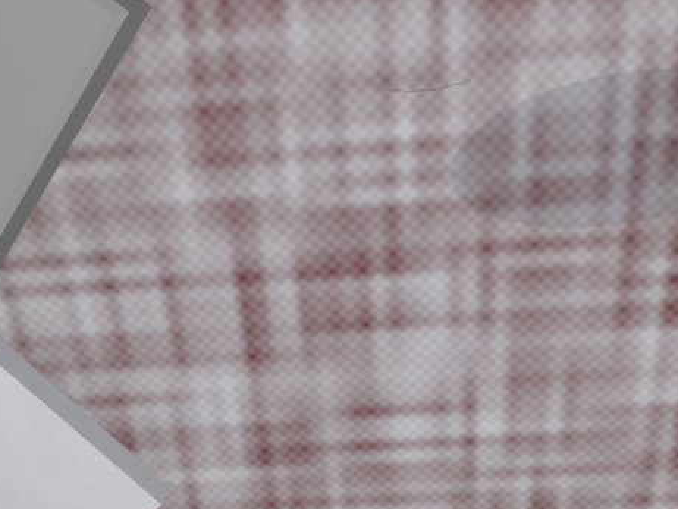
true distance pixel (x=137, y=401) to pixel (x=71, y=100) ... 3 in
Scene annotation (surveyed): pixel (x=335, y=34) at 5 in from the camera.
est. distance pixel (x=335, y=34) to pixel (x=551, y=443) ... 4 in
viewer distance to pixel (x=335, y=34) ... 5 in
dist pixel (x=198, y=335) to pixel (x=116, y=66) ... 2 in
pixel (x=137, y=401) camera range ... 6 in
